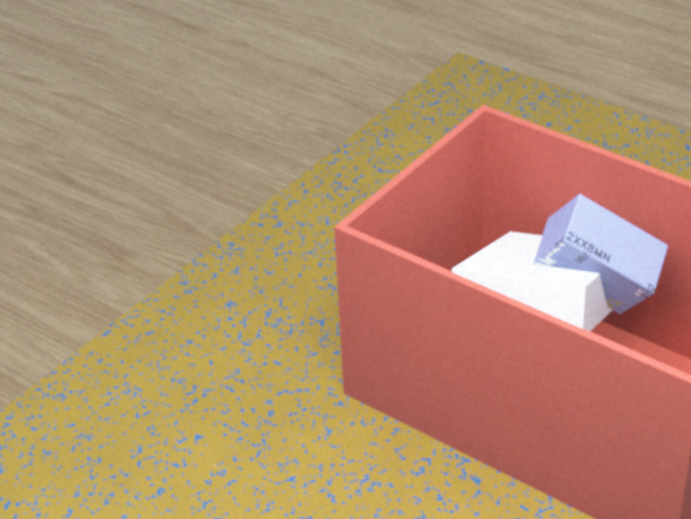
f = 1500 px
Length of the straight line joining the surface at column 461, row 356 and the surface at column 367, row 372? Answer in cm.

Approximately 10.9 centimeters

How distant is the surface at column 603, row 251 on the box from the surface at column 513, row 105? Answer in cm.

Approximately 46.5 centimeters

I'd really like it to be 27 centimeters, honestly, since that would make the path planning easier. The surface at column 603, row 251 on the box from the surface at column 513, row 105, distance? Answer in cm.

Approximately 46.5 centimeters

